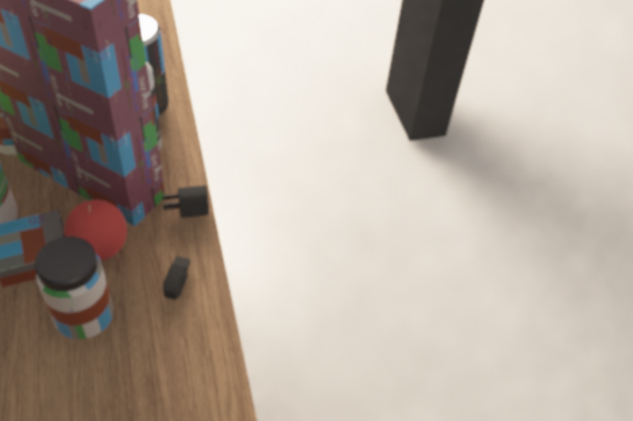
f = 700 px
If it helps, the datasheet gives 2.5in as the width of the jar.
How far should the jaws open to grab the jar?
2.5in, as you mentioned.
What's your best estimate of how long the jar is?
4.5in end to end.
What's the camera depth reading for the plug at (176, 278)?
It's 31.5in away.
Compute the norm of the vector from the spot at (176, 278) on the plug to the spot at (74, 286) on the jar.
I get 5.3in.
